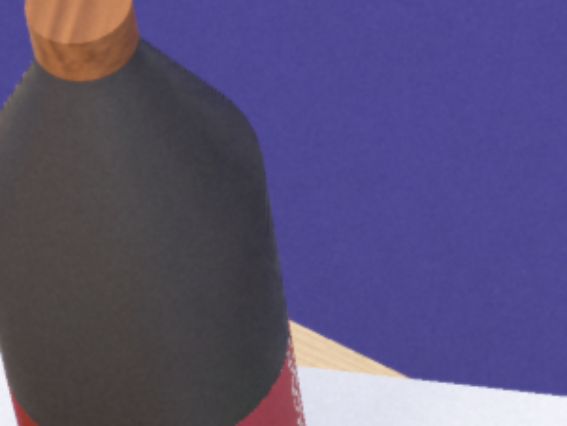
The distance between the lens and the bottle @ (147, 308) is 1.3 m.
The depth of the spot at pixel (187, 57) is 2.6 m.
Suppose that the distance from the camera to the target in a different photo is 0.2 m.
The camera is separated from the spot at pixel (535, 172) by 2.5 m.
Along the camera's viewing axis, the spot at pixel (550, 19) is 2.5 m out.
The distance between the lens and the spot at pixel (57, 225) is 1.3 m.
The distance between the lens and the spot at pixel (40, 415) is 1.4 m.
